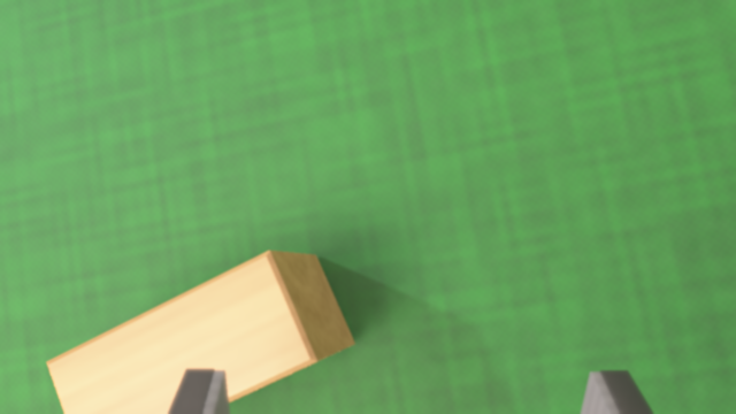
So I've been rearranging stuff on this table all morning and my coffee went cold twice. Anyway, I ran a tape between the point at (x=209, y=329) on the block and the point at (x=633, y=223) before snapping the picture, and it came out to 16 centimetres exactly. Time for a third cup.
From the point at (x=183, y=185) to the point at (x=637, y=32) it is 19.8 centimetres.
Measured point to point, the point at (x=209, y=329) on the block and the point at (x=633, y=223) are 16 centimetres apart.
